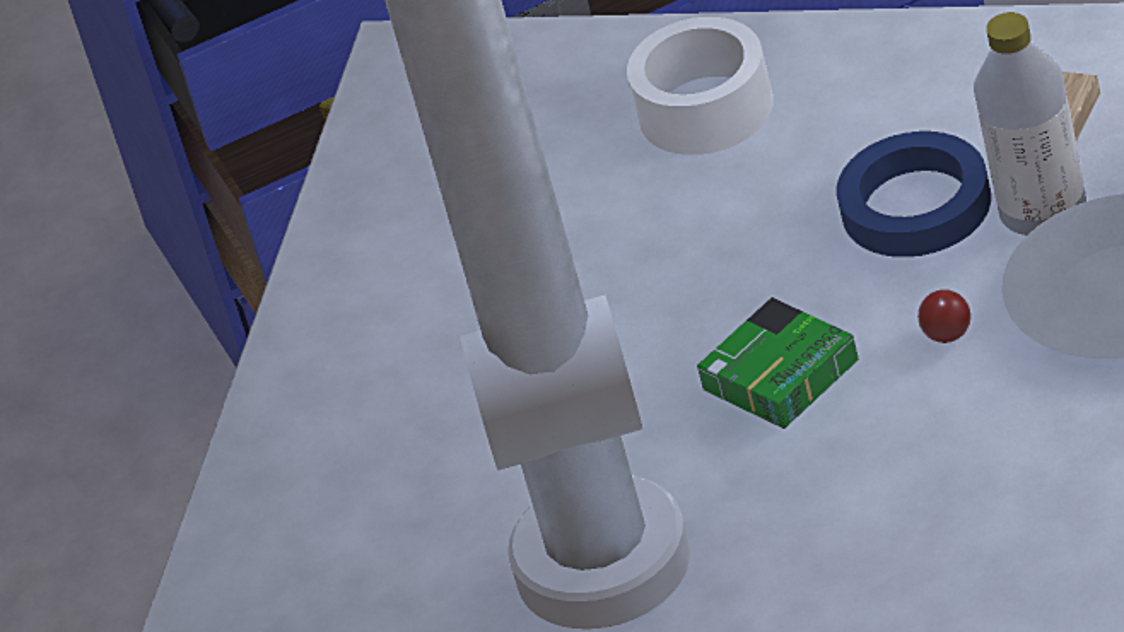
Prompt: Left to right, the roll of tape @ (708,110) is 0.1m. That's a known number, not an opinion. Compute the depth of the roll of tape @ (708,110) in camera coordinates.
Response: Depth: 3.83m.

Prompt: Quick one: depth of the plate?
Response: That's 3.67m.

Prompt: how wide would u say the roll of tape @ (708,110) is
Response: Using the given value, 0.1m.

